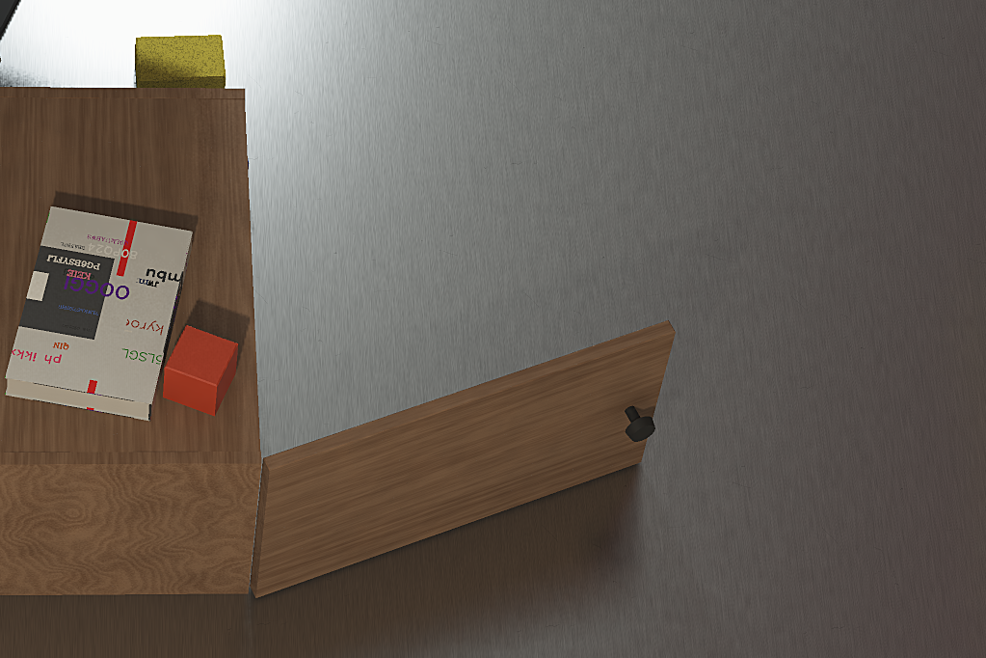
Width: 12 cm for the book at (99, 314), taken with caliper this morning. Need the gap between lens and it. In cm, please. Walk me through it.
Real span ≈ 12.0 cm (your figure)
Endpoints: (27, 296), (171, 330)
Apparent span = √((171 - 27)² + (330 - 296)²) = 148 px
Focal length ≈ 3530 px
Depth = focal length × real span / apparent span = 3530 × 12.0 / 148 = 286.2 cm
